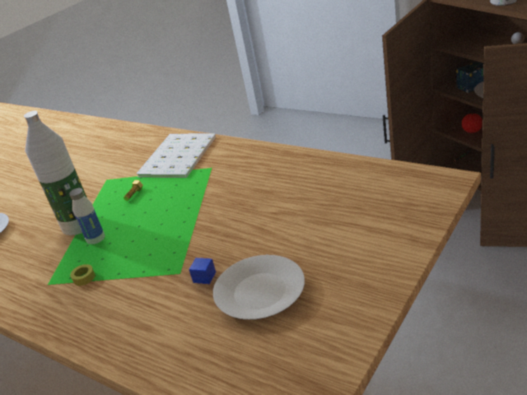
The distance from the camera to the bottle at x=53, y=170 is 1.367 meters.
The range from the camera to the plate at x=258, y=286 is 1.181 meters.
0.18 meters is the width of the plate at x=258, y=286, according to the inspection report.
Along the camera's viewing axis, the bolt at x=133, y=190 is 1.563 meters out.
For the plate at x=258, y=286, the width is 0.18 meters.
